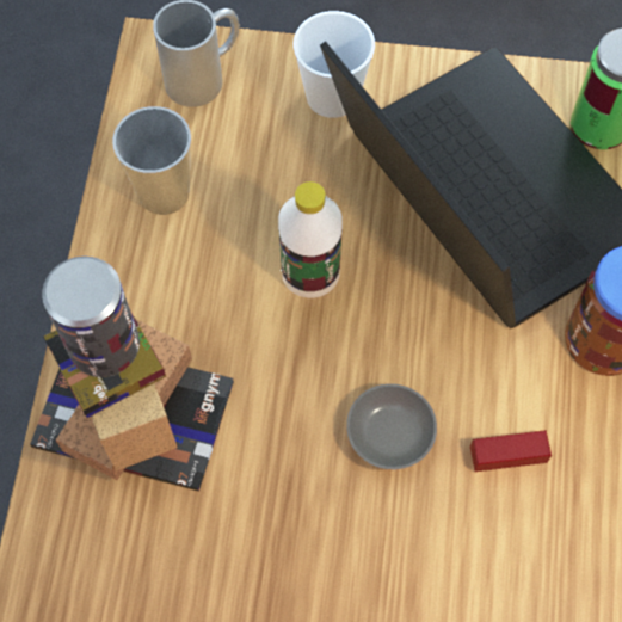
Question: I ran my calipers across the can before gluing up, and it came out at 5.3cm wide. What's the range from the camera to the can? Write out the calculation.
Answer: Real span ≈ 5.3 cm (as stated)
Opposite edges: (58, 333), (125, 300)
Span in the image = √((125 − 58)² + (333 − 300)²) = 75 px
Focal length ≈ 1160 px
Depth = focal length × real span ÷ span in the image = 1160 × 5.3 ÷ 75 = 82.0 cm
